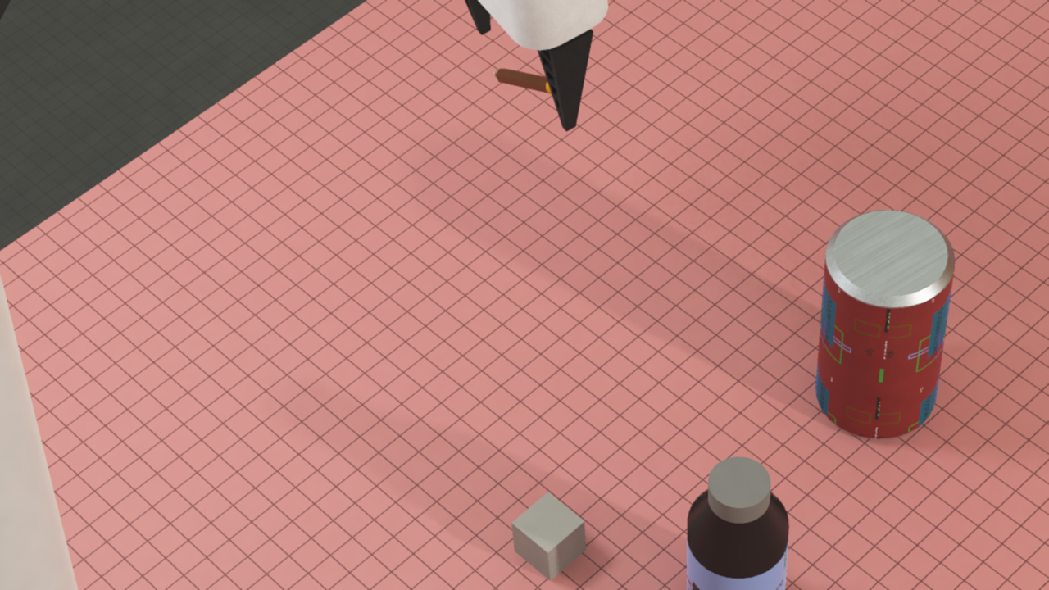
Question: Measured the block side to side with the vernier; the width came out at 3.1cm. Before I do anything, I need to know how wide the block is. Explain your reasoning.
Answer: Physical size ≈ 3.1 cm (given)
Answer: 3.1 cm
